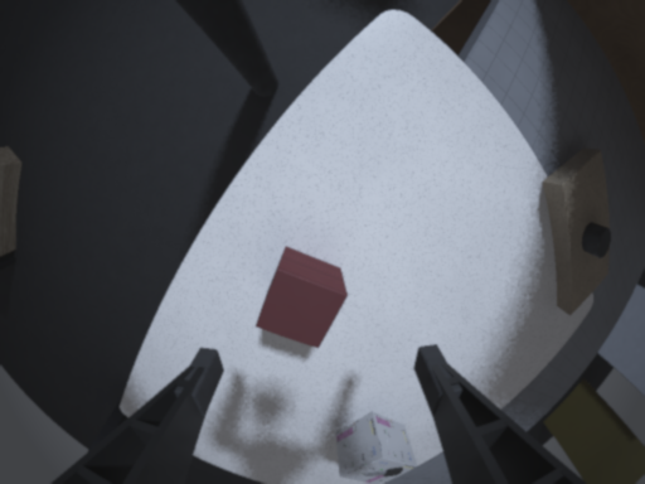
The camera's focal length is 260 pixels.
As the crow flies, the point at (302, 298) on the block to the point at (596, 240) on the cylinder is 259 millimetres.
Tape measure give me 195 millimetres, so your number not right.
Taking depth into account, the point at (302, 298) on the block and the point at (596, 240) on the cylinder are 195 millimetres apart.
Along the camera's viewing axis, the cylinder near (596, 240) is 104 millimetres out.
